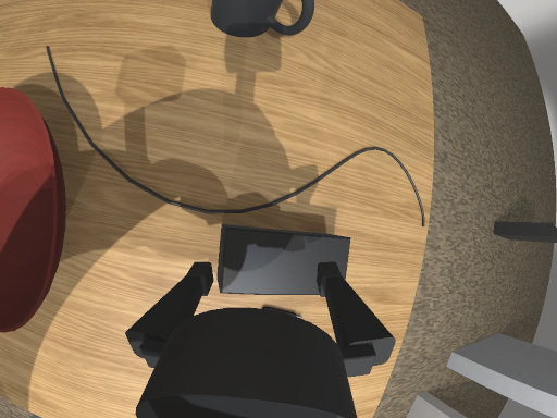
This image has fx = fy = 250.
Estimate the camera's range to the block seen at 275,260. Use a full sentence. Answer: In camera coordinates, the block seen at 275,260 has a depth of 171 millimeters.
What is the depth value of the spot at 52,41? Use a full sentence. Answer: The spot at 52,41 sits 146 millimeters from the camera.
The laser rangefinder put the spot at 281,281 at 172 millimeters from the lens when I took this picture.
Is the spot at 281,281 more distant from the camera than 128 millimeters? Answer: yep
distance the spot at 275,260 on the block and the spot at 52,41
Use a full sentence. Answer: The vector from the spot at 275,260 on the block to the spot at 52,41 has a length of 320 millimeters.
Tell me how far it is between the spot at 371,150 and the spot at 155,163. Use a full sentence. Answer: The Euclidean distance from the spot at 371,150 to the spot at 155,163 measures 208 millimeters.
